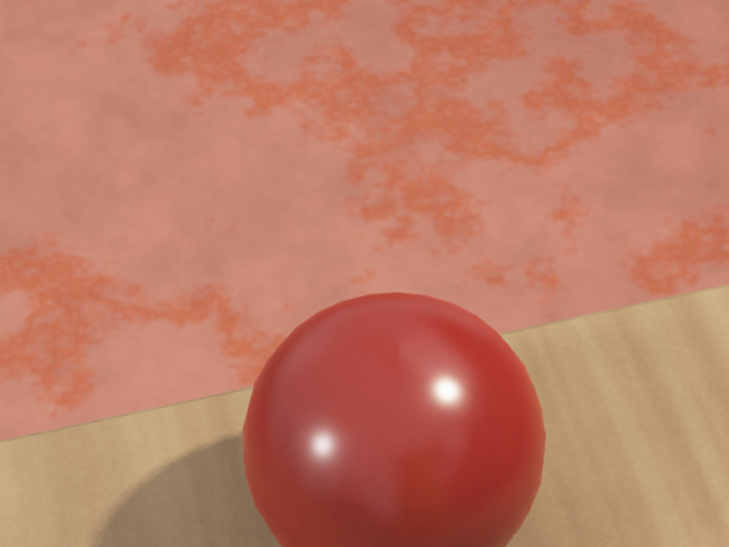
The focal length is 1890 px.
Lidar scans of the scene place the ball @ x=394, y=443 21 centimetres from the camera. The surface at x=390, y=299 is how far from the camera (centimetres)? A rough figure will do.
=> 22
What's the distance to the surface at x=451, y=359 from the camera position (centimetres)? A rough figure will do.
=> 21
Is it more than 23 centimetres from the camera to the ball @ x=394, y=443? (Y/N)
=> N
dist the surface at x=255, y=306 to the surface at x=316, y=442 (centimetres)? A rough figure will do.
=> 92
